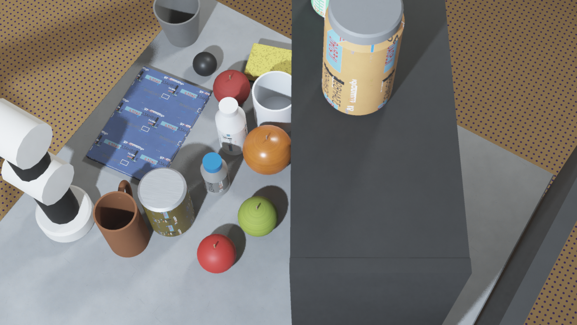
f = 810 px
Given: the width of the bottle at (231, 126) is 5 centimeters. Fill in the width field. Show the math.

Physical span = 5.0 cm (your figure)
There's nothing to calculate: the width is 5.0 cm.
